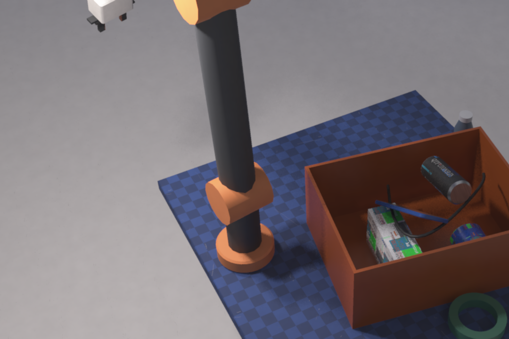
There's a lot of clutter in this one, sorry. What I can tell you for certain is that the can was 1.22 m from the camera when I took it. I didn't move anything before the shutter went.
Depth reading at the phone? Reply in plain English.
1.17 m from the camera.
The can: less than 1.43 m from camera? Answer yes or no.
yes
